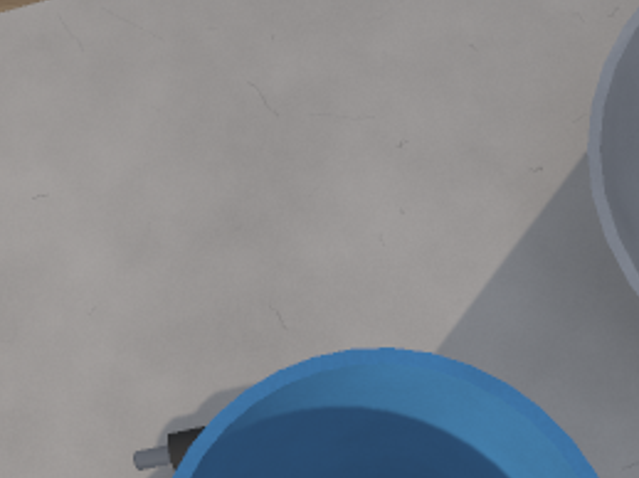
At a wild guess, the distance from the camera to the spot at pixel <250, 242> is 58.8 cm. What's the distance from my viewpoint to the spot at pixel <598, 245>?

It's roughly 31.2 cm from the lens.

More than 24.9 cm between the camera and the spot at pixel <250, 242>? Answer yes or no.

Yes.

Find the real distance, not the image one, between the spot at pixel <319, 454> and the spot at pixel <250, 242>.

Straight line: 9.6 cm.

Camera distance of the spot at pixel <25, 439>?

It's roughly 30.3 cm from the lens.

